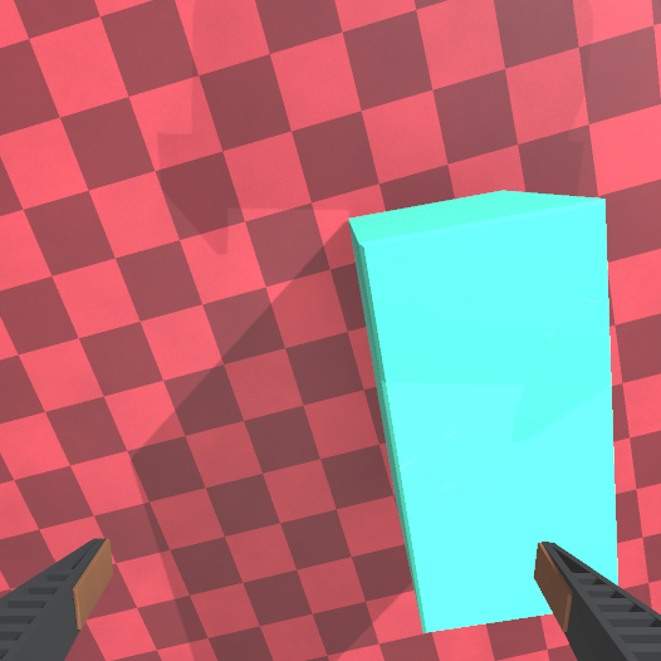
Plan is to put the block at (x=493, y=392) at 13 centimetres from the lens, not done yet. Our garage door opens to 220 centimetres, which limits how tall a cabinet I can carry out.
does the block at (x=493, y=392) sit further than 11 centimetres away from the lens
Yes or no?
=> Yes.
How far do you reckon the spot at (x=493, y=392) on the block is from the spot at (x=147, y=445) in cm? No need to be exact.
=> 17 centimetres.
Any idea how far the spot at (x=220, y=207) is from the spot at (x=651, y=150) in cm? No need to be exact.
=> 17 centimetres.
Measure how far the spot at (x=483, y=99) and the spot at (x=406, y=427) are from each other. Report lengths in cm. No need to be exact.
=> 13 centimetres.
